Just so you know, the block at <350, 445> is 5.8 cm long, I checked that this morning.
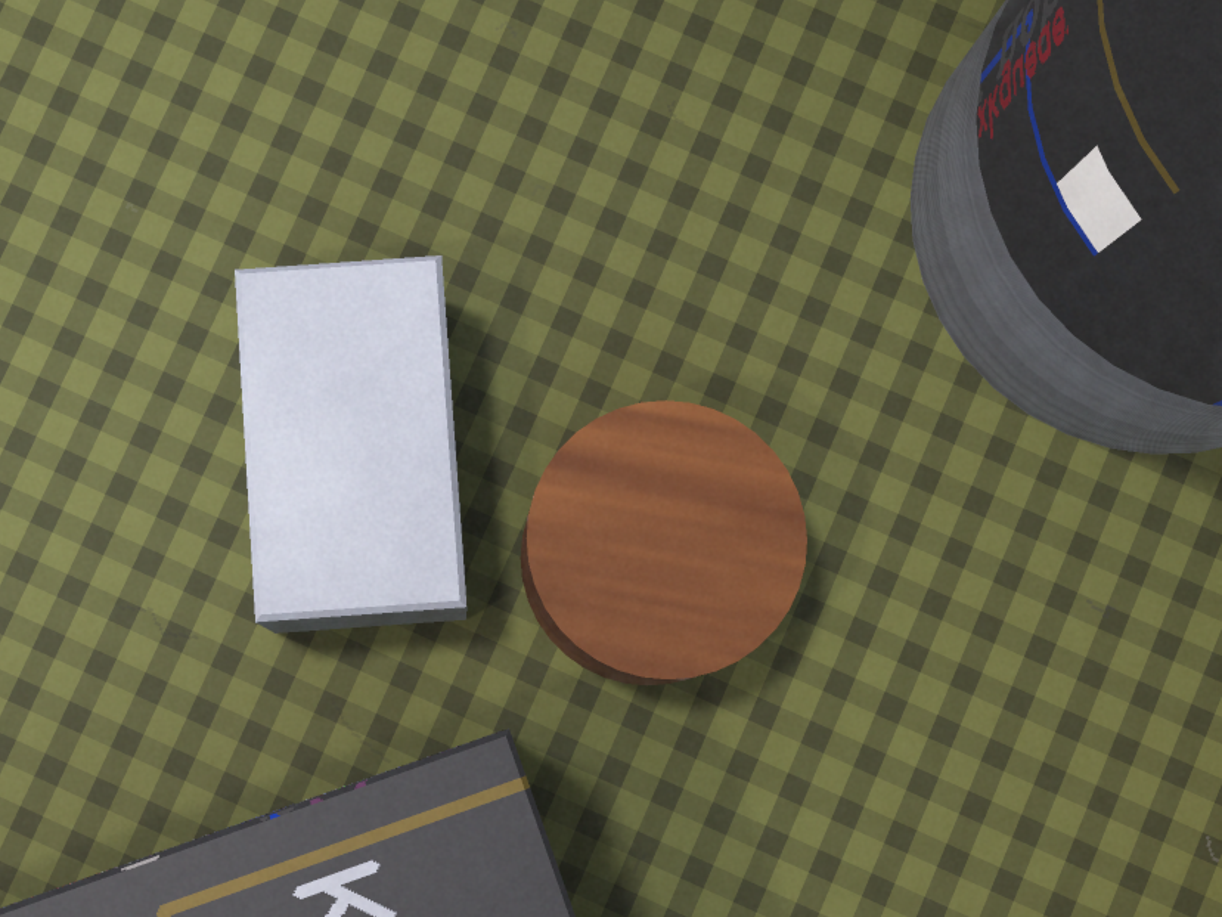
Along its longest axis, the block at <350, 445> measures 5.8 cm.
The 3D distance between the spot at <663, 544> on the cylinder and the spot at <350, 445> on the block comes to 5.2 cm.
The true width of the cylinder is 4.6 cm.
